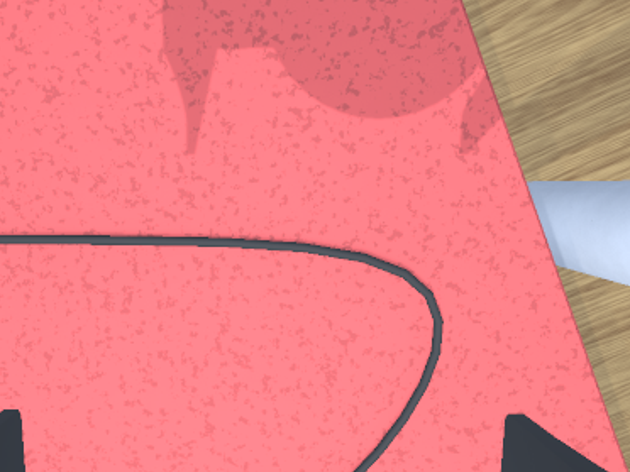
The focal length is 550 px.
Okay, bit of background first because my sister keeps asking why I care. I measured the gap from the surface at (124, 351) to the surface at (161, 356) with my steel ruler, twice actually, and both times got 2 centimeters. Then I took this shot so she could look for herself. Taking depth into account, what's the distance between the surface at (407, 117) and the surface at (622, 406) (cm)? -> About 123.8 cm
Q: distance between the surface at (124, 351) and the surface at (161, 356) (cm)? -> 2 cm
